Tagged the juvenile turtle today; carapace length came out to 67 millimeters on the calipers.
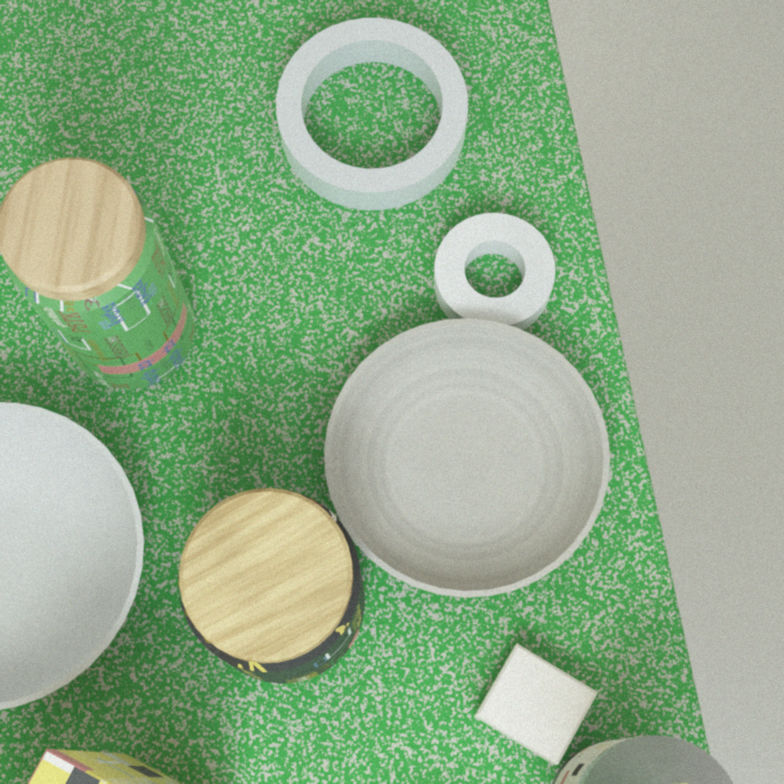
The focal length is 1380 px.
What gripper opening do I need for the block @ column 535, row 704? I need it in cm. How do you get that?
Depth ≈ 66.0 cm
Endpoints: (494, 679), (576, 729)
Size in pixels = sqrt((576 - 494)^2 + (729 - 679)^2) = 96 px
True size = depth * size in pixels / focal length = 66.0 * 96 / 1380 = 4.6 cm
